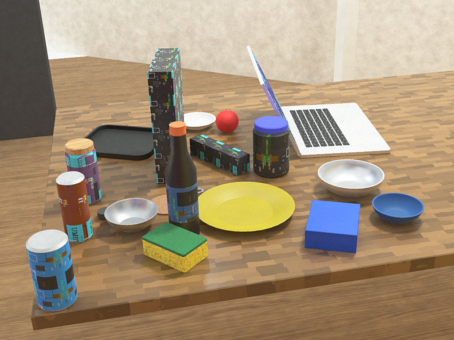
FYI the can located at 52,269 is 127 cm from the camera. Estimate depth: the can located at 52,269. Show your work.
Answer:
Distance ~ 127.0 cm (your figure)
Answer: 127.0 cm
